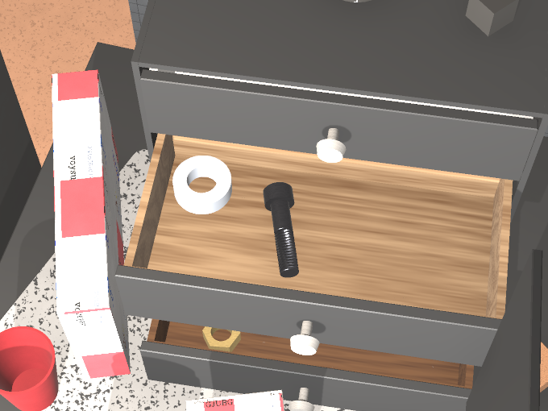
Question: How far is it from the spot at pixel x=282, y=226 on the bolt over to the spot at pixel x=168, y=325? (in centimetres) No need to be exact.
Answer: About 26 cm.

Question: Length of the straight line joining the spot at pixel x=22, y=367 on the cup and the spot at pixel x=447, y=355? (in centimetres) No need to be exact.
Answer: About 51 cm.

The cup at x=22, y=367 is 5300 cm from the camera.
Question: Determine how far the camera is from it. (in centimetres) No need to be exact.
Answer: That 5300 cm doesn't fit this picture. I'd estimate 124 cm.

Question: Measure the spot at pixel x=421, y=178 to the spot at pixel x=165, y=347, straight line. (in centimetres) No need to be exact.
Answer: About 33 cm.

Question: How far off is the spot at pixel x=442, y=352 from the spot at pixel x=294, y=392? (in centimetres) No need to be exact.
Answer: About 23 cm.

